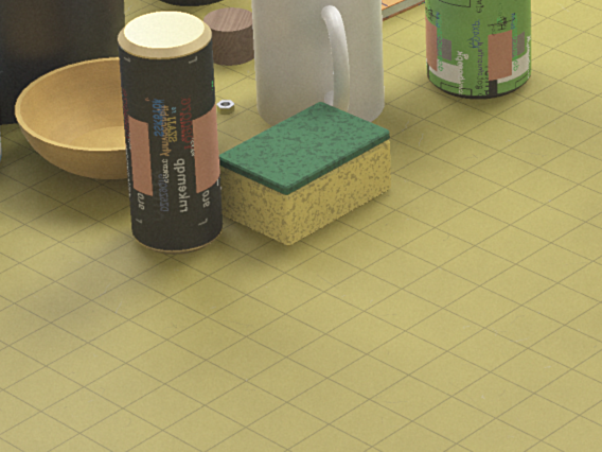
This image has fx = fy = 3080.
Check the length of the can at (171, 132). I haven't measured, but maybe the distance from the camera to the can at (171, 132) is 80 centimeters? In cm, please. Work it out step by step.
Distance ≈ 175.6 cm
Edges: (162, 11), (180, 254)
Size in pixels = sqrt((180 - 162)^2 + (254 - 11)^2) = 244 px
True size = distance * size in pixels / focal length = 175.6 * 244 / 3080 = 13.9 cm
